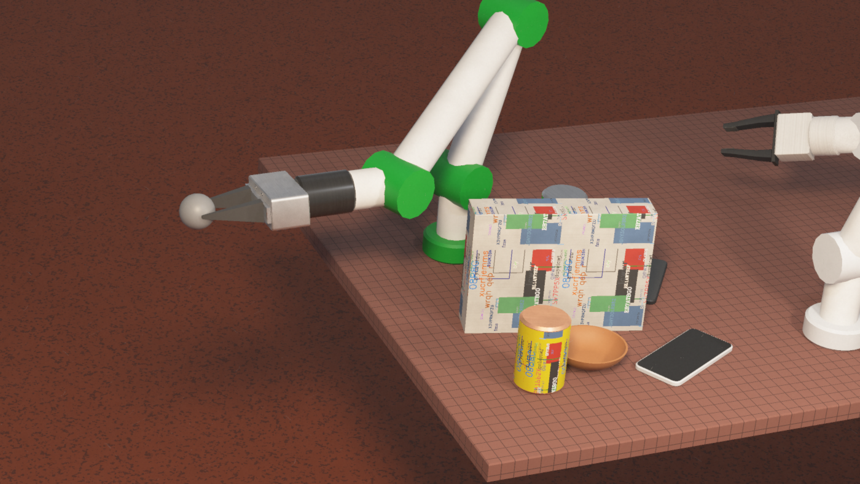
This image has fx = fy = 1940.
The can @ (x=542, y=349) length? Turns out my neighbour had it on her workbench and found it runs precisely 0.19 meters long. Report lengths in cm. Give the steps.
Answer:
Real size = 19.0 cm (your figure)
No estimate is needed, so the answer is 19.0 cm.
